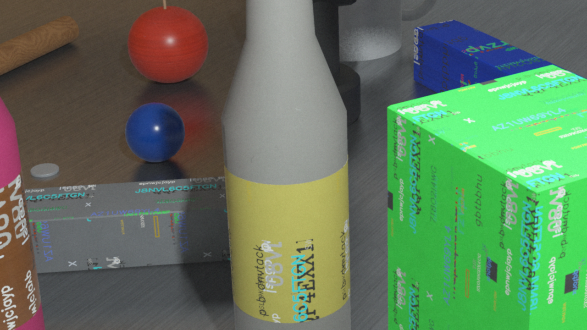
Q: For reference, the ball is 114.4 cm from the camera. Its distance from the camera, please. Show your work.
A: Distance from the camera ~ 114.4 cm (from the question)
Answer: 114.4 cm
